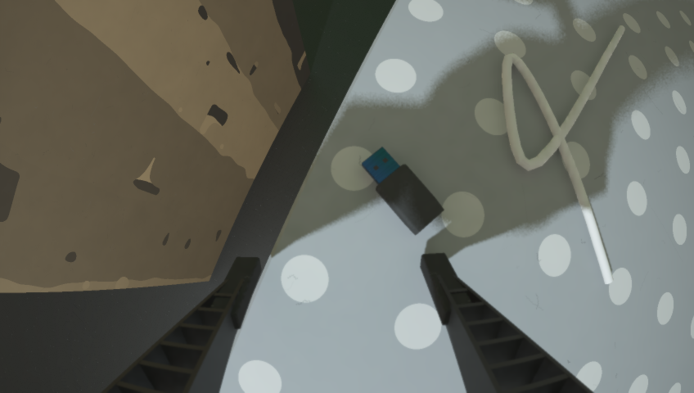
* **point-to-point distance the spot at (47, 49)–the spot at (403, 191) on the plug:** 40.3 cm
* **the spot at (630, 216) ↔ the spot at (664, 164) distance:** 5.9 cm
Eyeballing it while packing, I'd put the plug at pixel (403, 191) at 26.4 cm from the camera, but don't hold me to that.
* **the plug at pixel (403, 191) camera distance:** 13.2 cm
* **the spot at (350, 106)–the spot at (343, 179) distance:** 3.6 cm
